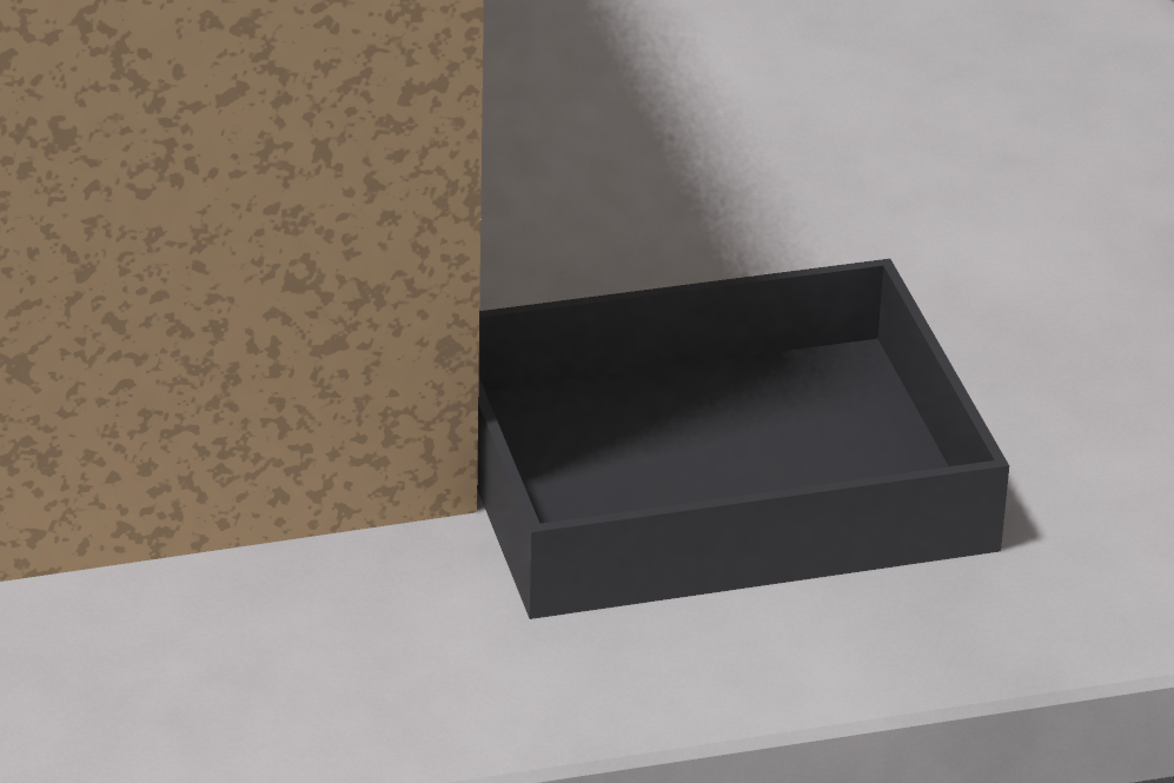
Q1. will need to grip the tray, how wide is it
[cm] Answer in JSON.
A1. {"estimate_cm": 11.5}

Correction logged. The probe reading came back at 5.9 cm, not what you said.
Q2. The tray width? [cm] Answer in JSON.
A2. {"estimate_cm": 5.9}

